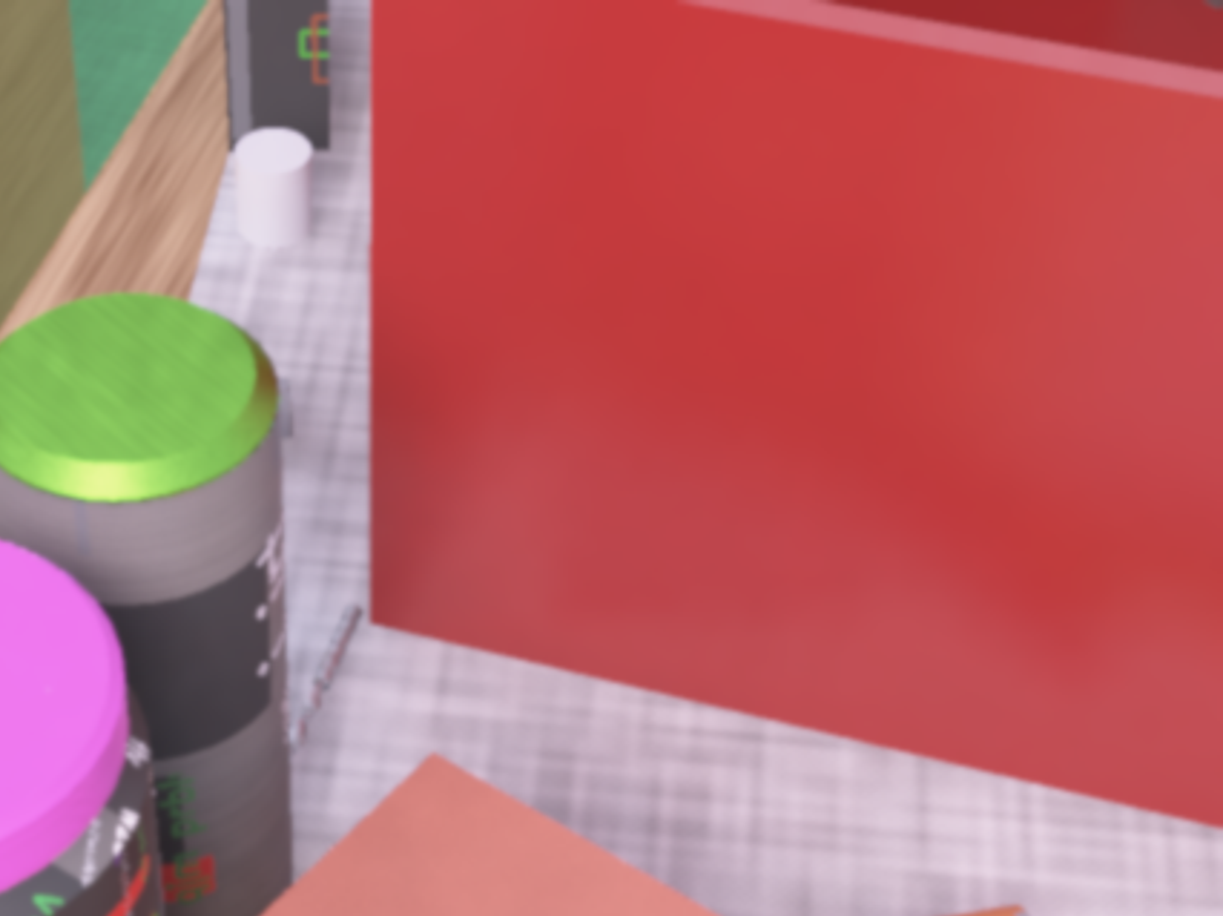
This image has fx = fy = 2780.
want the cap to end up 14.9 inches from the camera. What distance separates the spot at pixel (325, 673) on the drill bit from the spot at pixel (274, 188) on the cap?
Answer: ~6.2 inches
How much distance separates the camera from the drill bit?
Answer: ~23.6 inches
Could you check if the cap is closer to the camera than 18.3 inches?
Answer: nope
